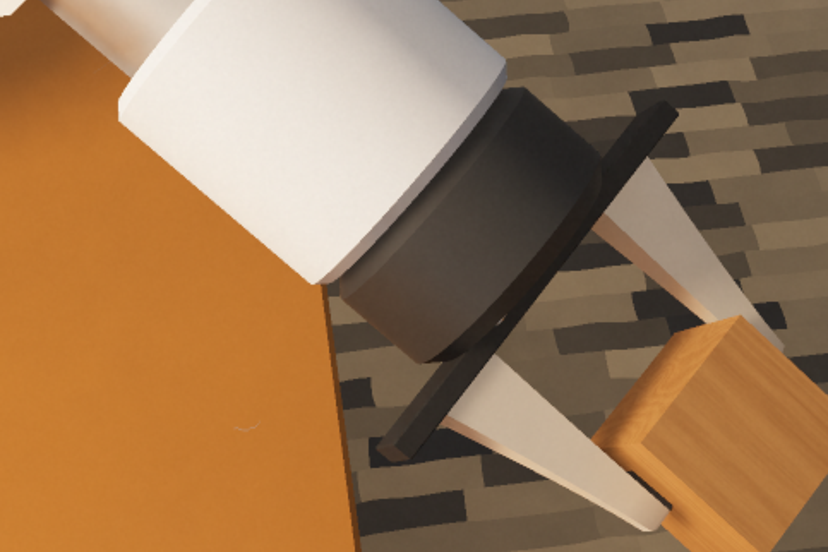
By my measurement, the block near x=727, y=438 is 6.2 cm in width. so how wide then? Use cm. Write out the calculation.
True size = 6.2 cm (given)
There's nothing to calculate: the width is 6.2 cm.
